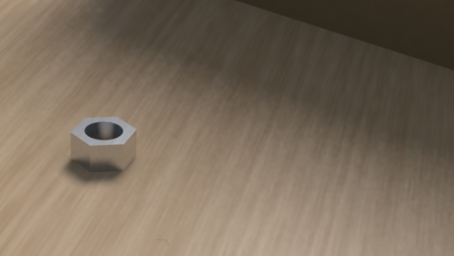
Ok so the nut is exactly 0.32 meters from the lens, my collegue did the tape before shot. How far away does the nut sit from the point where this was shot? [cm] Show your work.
Depth ≈ 32.0 cm (as stated)
There's nothing to calculate: the depth is 32.0 cm.
